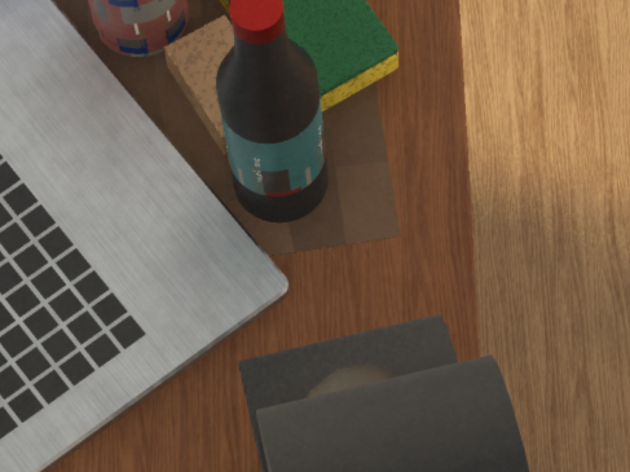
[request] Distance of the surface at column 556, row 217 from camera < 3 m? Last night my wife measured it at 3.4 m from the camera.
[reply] No
